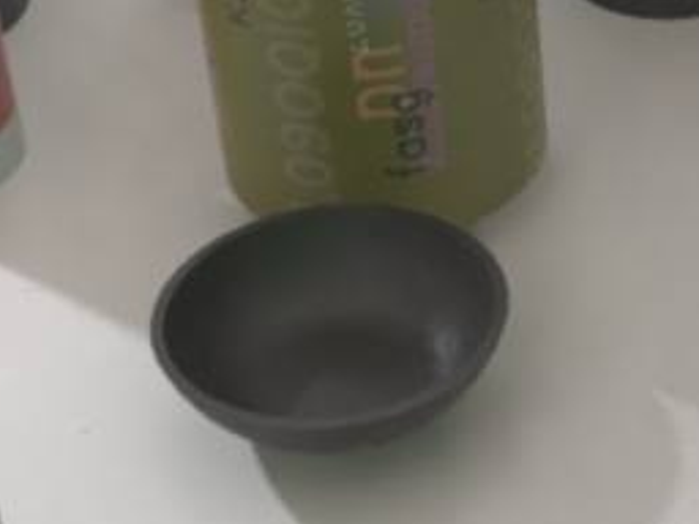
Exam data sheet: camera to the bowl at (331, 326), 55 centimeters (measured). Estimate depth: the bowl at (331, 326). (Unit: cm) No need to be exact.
55 centimeters.
